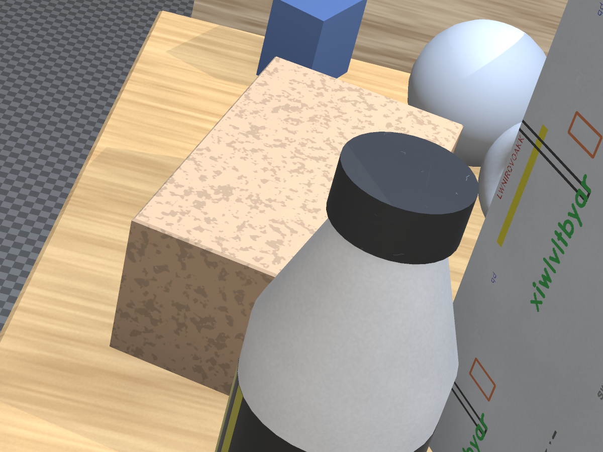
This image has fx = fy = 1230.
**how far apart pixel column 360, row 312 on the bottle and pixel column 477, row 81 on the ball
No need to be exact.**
0.29 m

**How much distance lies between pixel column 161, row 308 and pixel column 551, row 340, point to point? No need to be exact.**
0.13 m

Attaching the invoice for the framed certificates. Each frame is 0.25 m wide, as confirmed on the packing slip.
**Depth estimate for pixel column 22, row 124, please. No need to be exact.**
2.01 m

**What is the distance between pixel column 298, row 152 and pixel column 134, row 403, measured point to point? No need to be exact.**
0.11 m

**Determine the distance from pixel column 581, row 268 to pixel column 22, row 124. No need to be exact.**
1.77 m

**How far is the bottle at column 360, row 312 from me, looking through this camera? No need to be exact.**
0.26 m

